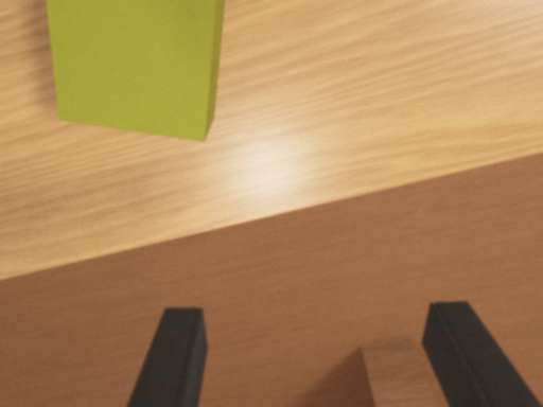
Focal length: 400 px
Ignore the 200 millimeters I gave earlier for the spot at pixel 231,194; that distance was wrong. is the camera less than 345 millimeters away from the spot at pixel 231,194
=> yep
